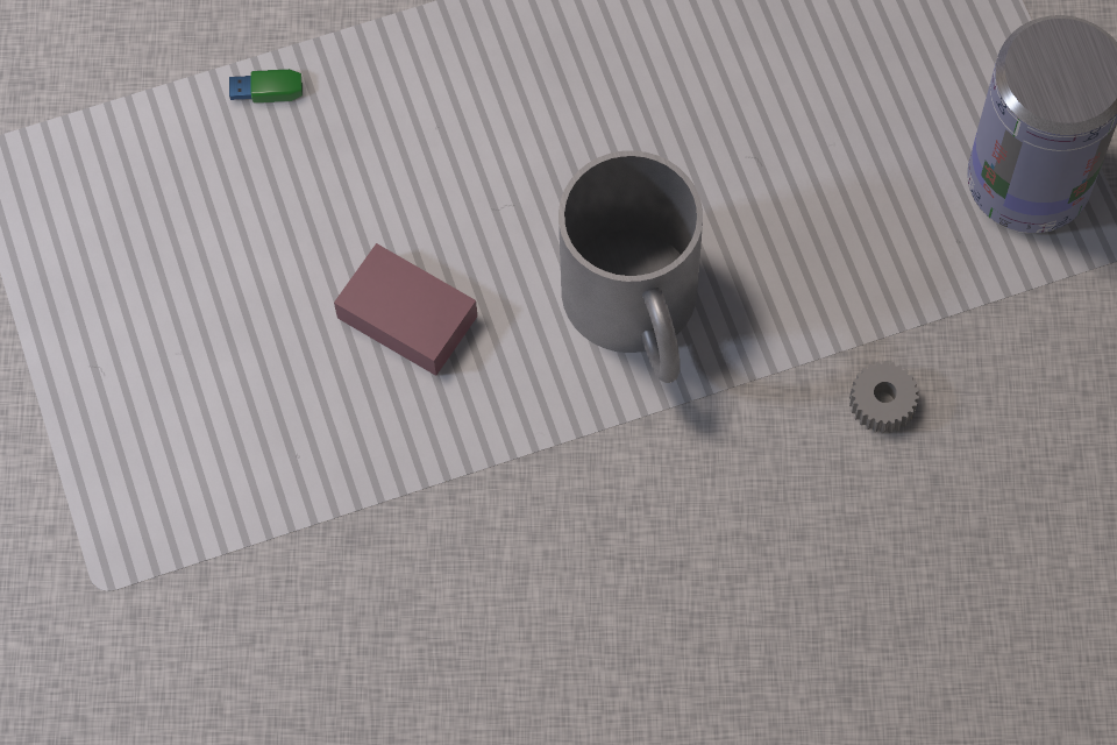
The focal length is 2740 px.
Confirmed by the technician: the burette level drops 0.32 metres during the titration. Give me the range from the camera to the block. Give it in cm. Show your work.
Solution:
True span ≈ 4.3 cm
Edges: (385, 344), (427, 272)
Span in the image = √((427 − 385)² + (344 − 272)²) = 83 px
Depth = focal length × true span ÷ span in the image = 2740 × 4.3 ÷ 83 = 142.0 cm
